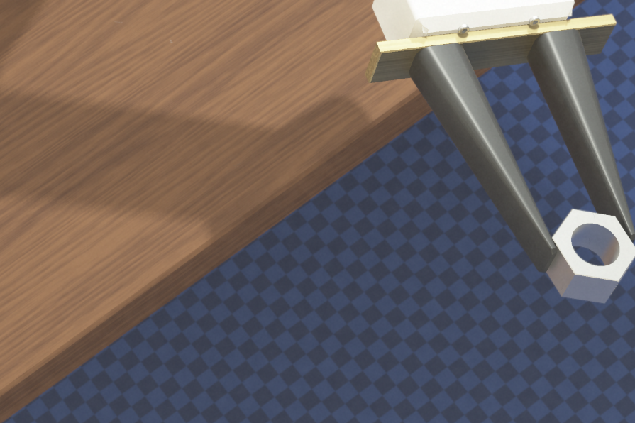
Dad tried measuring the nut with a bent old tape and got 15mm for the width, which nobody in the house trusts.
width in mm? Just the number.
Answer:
32
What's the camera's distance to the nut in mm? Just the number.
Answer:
774
